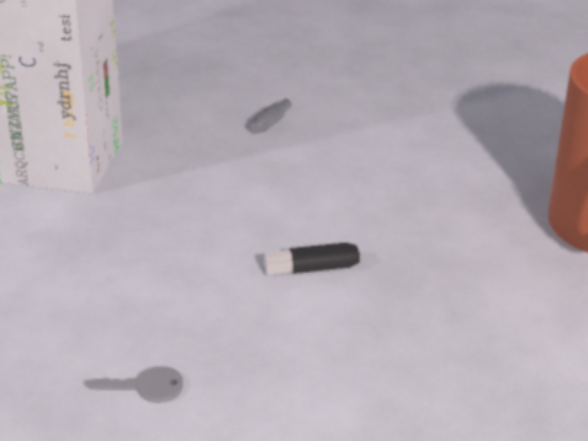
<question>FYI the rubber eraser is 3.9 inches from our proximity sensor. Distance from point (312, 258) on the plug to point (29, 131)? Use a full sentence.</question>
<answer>Taking depth into account, point (312, 258) on the plug and point (29, 131) are 7.6 inches apart.</answer>
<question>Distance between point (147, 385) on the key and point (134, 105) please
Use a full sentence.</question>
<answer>Point (147, 385) on the key and point (134, 105) are 11.3 inches apart.</answer>
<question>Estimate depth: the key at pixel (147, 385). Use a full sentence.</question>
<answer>The range from the camera to the key at pixel (147, 385) is 23.2 inches.</answer>
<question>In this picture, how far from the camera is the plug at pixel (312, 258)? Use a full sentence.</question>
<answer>In camera coordinates, the plug at pixel (312, 258) has a depth of 26.1 inches.</answer>
